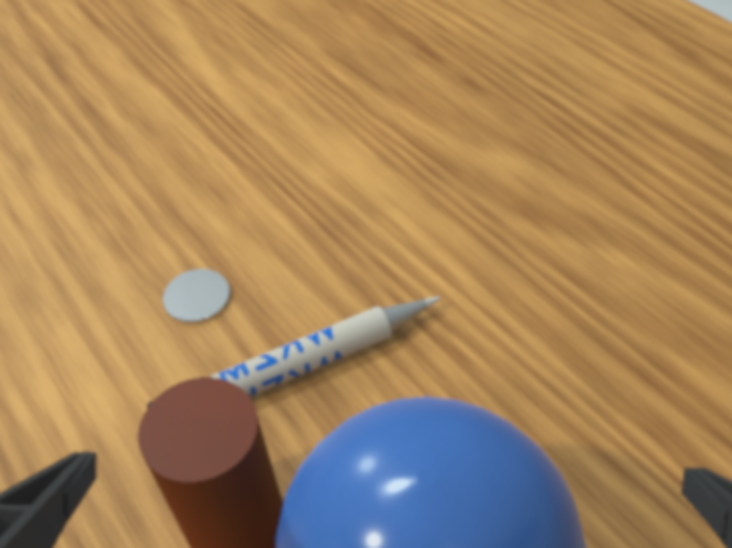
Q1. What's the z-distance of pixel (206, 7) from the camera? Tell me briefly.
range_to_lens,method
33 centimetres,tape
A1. No need to estimate: it's 33 centimetres.

